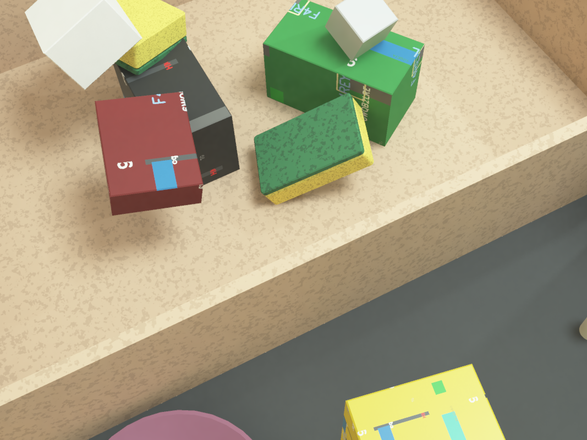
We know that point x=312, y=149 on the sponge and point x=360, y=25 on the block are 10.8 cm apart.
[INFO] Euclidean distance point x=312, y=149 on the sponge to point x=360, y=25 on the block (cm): 10.8
